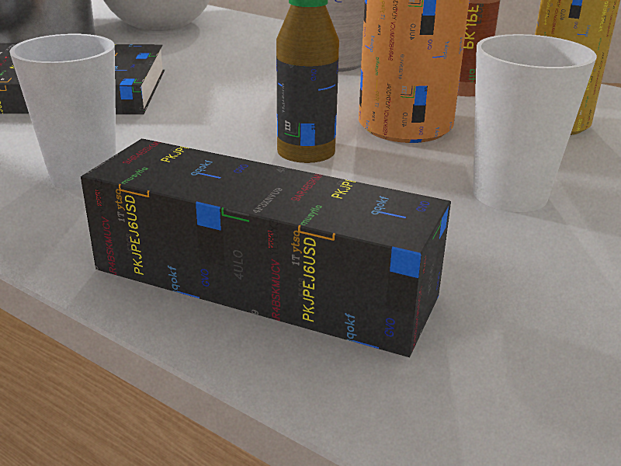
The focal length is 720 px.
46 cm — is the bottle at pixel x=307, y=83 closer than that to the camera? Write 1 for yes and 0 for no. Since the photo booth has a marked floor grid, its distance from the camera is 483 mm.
0
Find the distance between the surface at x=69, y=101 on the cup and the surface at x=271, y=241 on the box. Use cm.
18.4 cm
